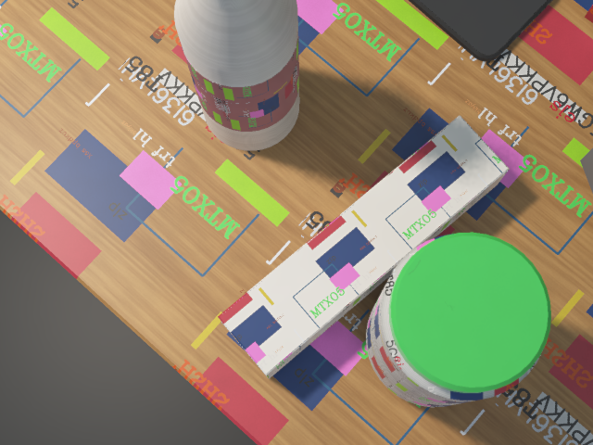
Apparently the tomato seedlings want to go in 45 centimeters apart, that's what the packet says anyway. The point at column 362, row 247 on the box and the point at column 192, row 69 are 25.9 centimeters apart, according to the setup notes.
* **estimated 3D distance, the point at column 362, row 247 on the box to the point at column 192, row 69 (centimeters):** 25.9
